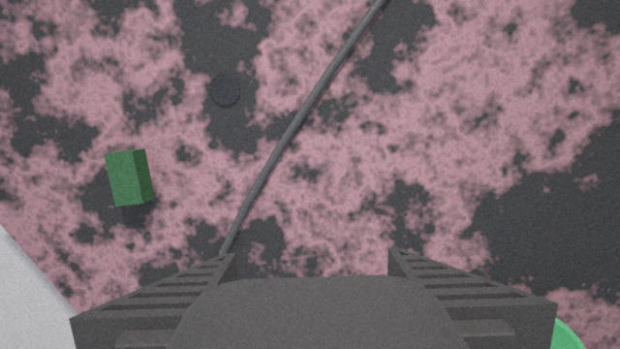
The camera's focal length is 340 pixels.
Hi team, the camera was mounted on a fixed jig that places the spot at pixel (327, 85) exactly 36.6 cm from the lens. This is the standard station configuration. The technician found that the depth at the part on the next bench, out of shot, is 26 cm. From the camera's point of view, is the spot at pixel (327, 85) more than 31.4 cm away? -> Yes
